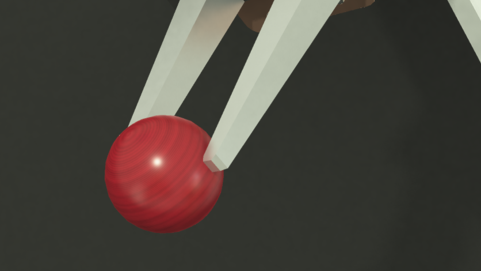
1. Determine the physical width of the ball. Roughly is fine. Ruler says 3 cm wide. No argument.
3 cm.
